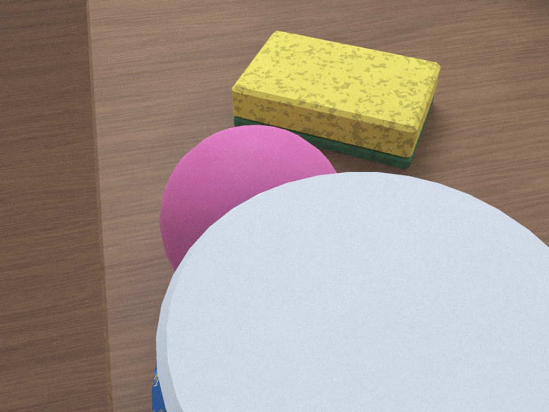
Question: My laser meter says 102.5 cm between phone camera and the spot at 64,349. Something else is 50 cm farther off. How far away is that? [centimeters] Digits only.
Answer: 152.5

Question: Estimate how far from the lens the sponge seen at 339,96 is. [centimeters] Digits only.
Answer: 29.3

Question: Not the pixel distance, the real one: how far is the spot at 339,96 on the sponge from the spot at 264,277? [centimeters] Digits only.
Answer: 19.3

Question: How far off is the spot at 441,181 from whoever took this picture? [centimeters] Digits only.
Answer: 28.8

